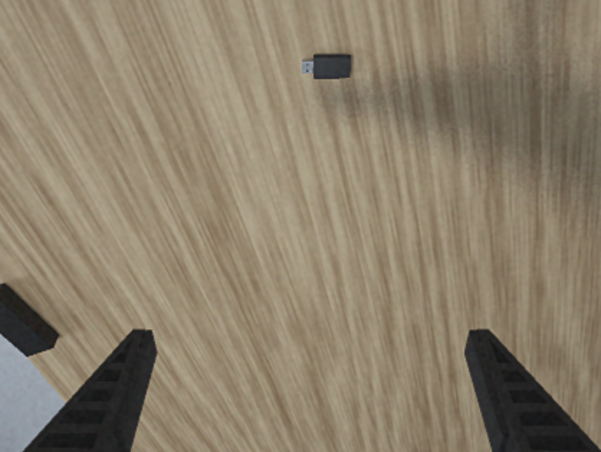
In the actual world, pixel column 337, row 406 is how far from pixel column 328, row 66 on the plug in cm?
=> 35
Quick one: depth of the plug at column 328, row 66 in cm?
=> 32.8
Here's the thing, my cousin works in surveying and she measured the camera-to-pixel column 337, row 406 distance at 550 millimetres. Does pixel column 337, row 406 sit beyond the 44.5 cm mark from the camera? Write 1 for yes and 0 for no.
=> 1
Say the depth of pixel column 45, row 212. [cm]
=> 39.7
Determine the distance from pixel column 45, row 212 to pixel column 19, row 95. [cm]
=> 9
